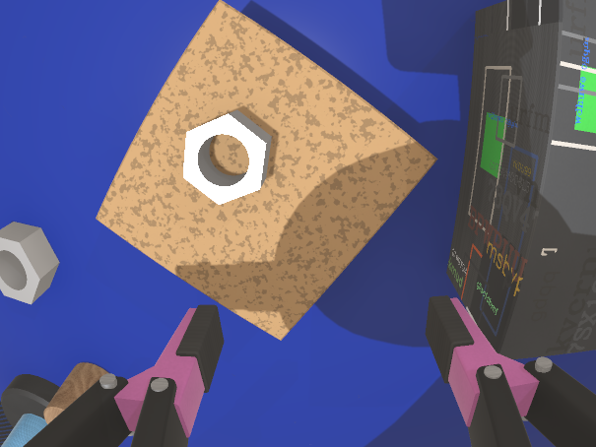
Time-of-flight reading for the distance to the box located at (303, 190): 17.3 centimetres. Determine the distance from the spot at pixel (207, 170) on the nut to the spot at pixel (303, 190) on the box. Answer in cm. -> 4.3
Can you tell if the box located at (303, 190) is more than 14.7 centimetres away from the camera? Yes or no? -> yes
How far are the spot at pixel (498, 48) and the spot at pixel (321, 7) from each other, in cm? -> 9
